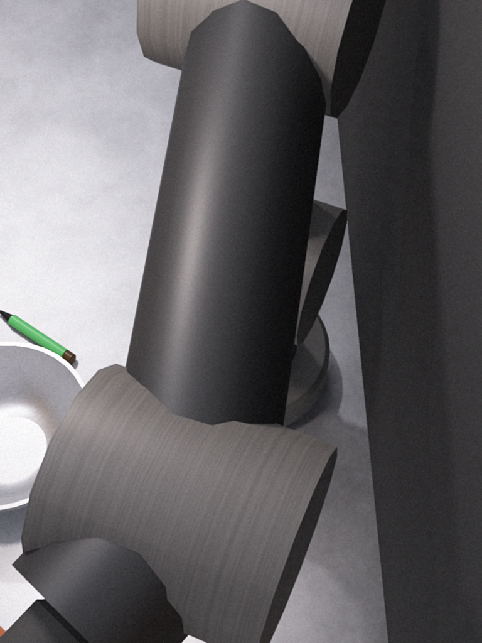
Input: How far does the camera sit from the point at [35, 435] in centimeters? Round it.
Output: around 85 cm
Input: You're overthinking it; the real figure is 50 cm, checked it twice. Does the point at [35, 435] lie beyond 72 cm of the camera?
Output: no
